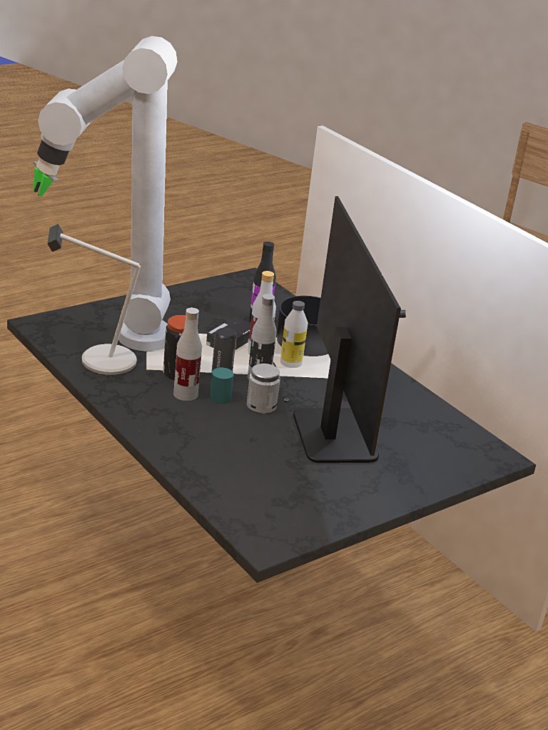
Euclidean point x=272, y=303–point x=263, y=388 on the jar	22 centimetres
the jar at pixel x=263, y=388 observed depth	276 centimetres
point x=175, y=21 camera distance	624 centimetres
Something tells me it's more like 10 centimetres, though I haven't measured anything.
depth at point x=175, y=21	624 centimetres
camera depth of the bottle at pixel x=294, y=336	297 centimetres
